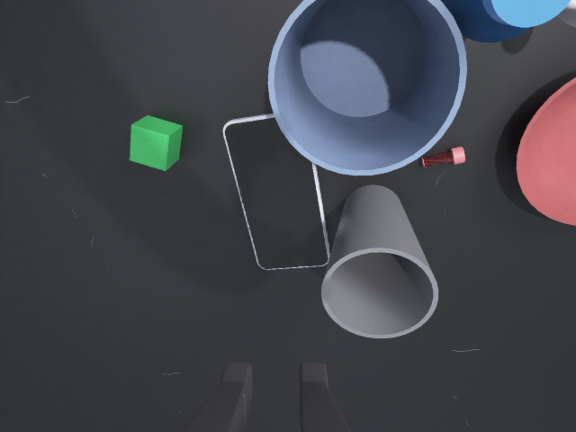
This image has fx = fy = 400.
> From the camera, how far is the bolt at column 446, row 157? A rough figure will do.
12 in
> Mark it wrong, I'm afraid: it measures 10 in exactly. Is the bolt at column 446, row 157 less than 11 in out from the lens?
yes
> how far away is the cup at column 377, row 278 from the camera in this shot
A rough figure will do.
10 in
